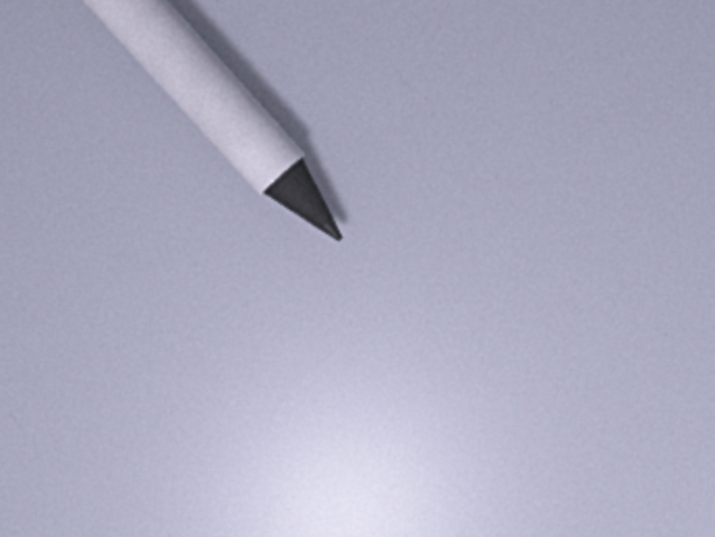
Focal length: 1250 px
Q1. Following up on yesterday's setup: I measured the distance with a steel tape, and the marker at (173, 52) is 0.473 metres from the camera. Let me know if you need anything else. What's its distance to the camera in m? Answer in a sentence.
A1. That's 0.473m.

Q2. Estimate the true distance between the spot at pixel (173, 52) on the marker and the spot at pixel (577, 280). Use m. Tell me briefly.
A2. 0.176m

